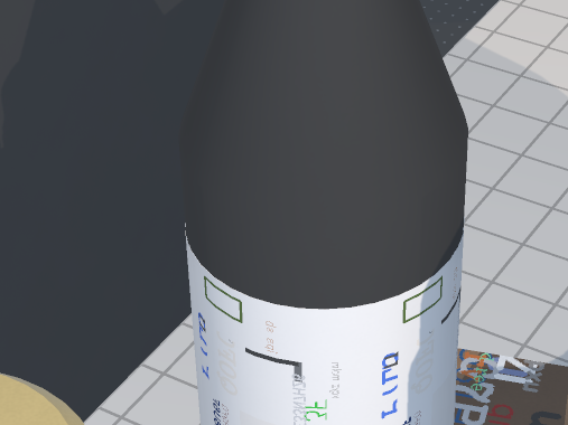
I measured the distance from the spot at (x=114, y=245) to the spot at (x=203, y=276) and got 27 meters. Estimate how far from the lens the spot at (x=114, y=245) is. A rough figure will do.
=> That's 0.95 meters.
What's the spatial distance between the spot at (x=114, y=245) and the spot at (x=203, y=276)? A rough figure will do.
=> I think there's been a mix-up: it looks like 0.57 meters, not 27 meters.
